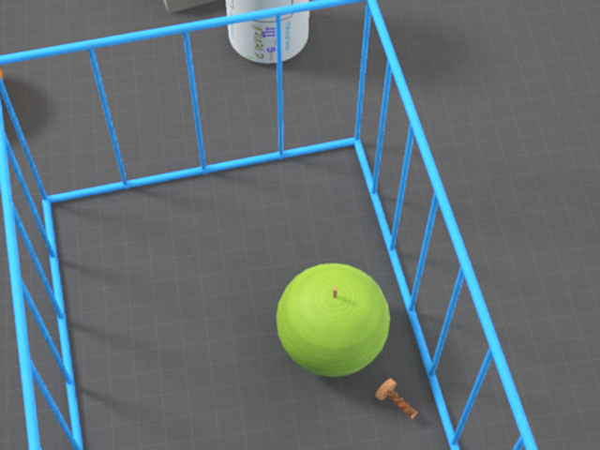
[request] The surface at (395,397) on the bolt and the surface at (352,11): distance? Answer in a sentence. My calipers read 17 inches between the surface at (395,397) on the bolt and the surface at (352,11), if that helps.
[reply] The Euclidean distance from the surface at (395,397) on the bolt to the surface at (352,11) measures 17 inches.
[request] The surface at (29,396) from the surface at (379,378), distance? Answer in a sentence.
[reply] The straight-line distance between the surface at (29,396) and the surface at (379,378) is 13 inches.
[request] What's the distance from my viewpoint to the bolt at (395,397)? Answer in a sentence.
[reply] In camera coordinates, the bolt at (395,397) has a depth of 34 inches.
